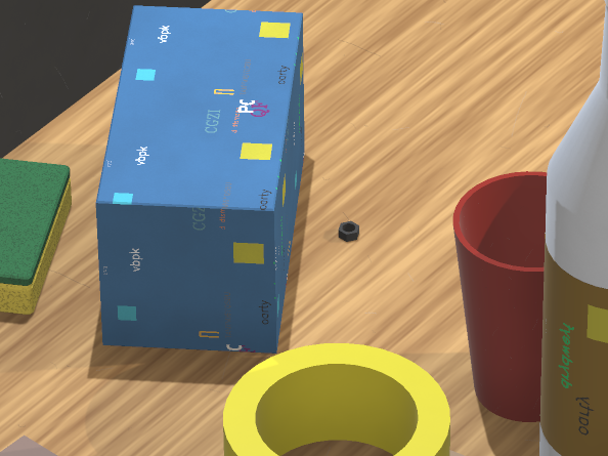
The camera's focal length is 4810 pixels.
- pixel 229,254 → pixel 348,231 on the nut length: 0.13 m.
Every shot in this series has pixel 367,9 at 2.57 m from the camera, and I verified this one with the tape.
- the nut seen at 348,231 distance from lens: 2.42 m.
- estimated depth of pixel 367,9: 2.57 m.
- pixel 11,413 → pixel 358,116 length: 0.29 m.
